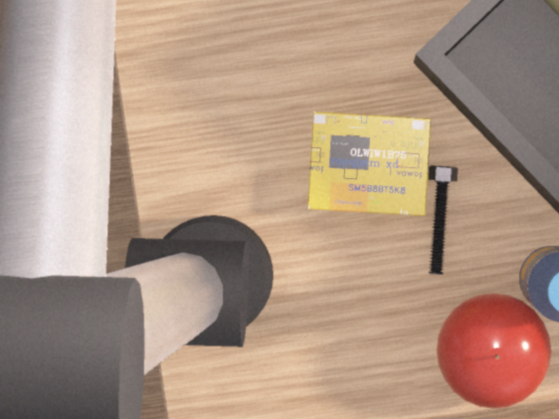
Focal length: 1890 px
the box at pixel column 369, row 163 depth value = 4.5ft
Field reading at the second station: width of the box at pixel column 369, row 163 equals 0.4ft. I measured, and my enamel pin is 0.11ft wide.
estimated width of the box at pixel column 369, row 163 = 0.4ft
